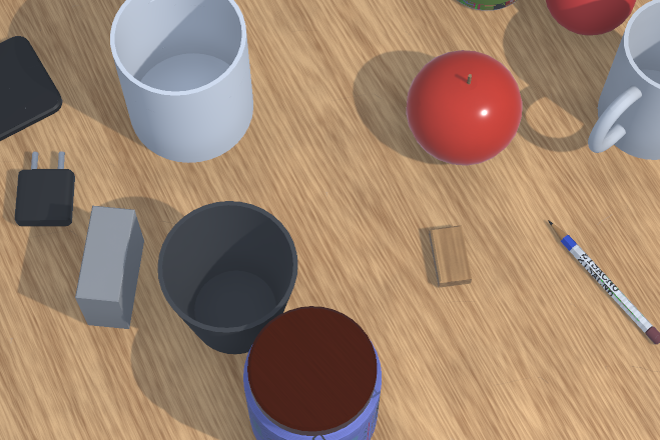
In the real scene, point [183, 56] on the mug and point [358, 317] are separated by 23.9 centimeters, point to point.
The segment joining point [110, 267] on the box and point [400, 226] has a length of 20.8 centimeters.
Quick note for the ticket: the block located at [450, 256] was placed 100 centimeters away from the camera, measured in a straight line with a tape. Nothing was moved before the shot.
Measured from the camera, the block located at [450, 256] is 100 centimeters away.
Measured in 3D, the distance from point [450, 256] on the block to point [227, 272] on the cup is 15.5 centimeters.
